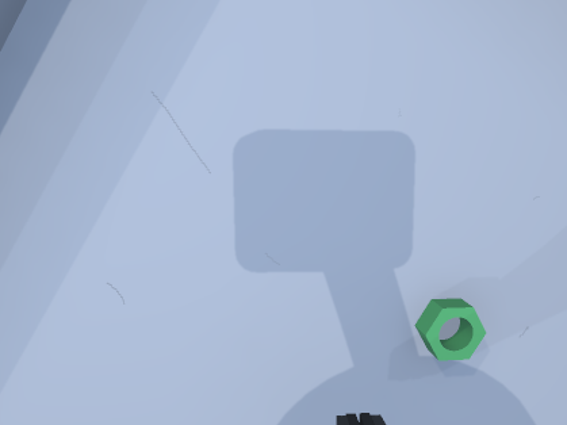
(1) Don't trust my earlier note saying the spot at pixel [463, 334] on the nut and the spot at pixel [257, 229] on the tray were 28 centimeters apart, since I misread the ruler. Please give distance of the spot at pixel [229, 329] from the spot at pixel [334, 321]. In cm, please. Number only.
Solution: 2.5
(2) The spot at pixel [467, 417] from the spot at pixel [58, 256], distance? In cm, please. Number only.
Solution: 10.7
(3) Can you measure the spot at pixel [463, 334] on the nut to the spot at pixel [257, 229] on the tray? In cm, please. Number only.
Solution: 5.6
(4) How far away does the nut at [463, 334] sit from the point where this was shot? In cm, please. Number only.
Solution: 15.2
